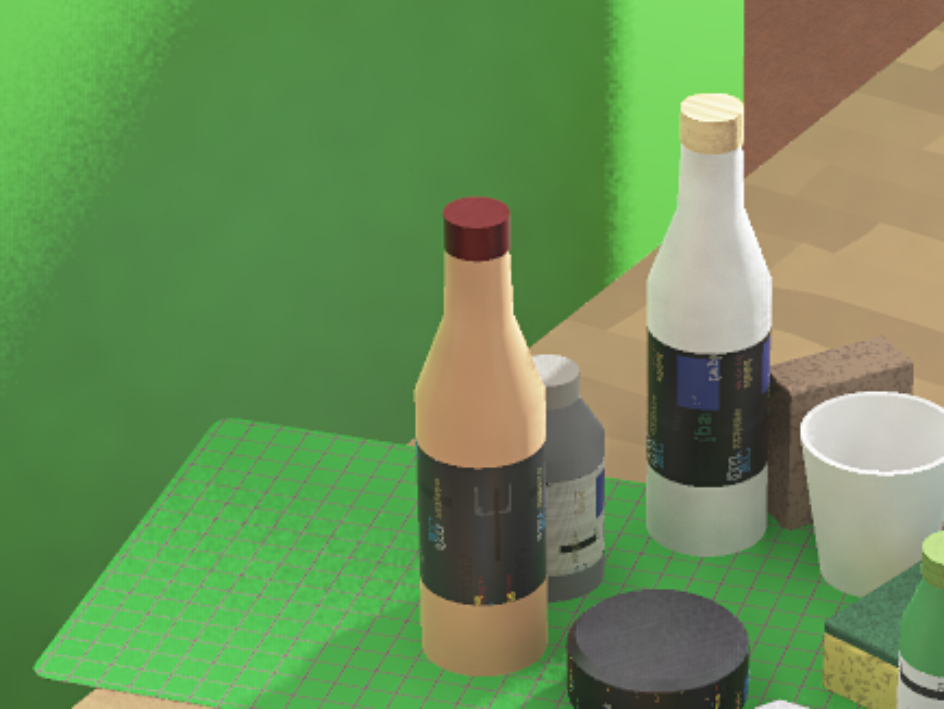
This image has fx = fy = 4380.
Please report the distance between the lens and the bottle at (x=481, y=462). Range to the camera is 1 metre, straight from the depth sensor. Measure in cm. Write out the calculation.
Distance ≈ 100.0 cm (your figure)
So the depth is 100.0 cm.
